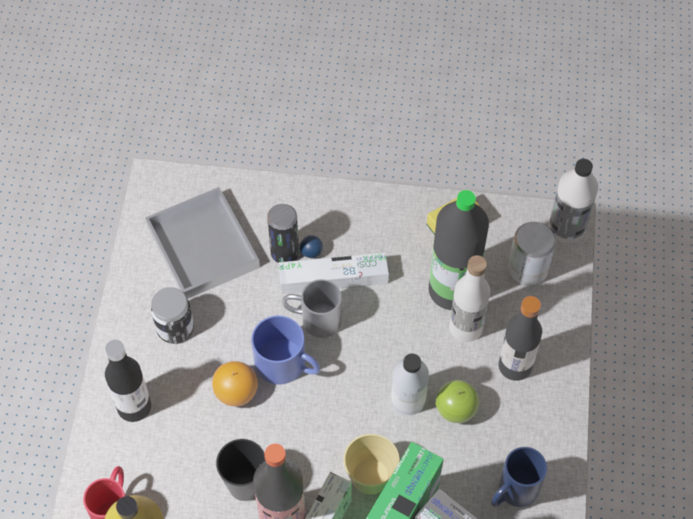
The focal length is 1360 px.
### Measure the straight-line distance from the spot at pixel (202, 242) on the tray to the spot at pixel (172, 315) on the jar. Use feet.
0.7

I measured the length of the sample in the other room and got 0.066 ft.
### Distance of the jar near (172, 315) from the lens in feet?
7.6

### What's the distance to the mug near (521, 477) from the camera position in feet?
7.5

